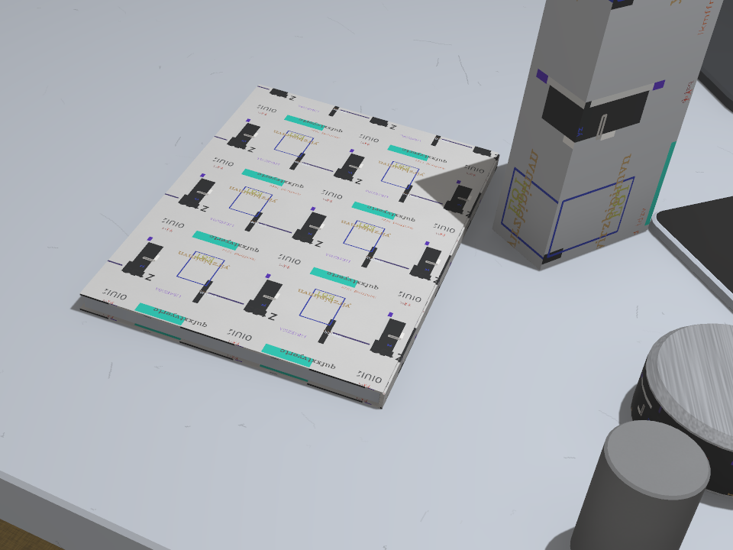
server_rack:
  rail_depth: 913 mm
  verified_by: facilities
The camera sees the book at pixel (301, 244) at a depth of 641 mm.
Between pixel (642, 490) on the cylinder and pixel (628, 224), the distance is 249 mm.
